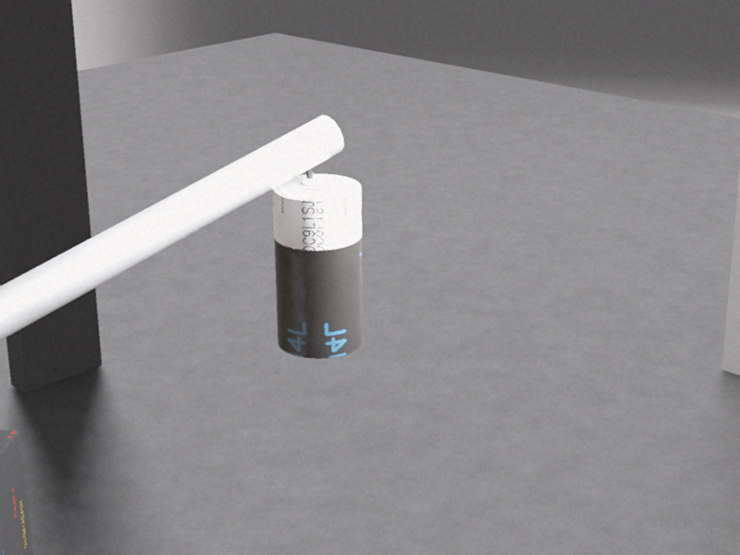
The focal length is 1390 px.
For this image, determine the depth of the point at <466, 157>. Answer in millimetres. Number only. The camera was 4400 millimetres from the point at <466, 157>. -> 4400
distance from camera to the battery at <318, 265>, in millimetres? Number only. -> 383
